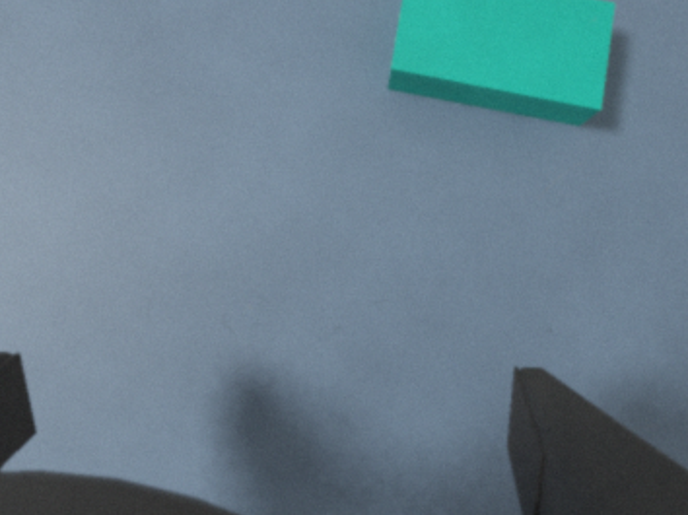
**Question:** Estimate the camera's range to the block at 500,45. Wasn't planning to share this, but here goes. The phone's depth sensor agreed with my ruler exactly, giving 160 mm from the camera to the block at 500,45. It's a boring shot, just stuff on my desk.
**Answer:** 160 mm

